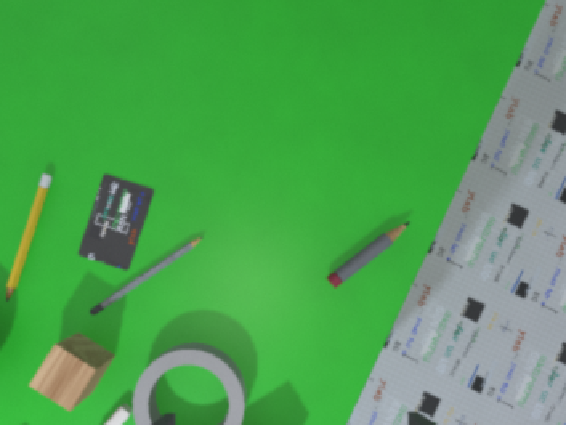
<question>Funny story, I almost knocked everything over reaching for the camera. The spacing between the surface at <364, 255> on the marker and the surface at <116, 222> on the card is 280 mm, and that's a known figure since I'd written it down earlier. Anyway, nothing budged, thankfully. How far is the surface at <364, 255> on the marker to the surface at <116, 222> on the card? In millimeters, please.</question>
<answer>280 mm.</answer>
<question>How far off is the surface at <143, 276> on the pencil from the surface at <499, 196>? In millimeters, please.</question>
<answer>1182 mm.</answer>
